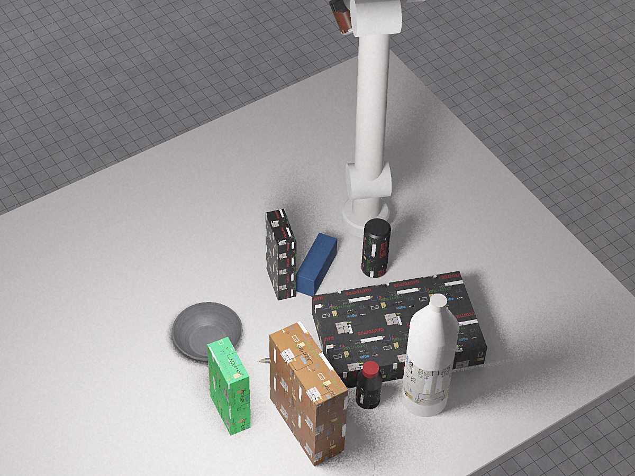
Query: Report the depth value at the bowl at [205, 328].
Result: About 279 centimetres
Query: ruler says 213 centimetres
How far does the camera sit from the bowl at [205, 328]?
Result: 213 centimetres
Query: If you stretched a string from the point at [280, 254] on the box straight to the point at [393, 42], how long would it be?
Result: About 147 centimetres
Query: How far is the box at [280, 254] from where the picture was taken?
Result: About 208 centimetres
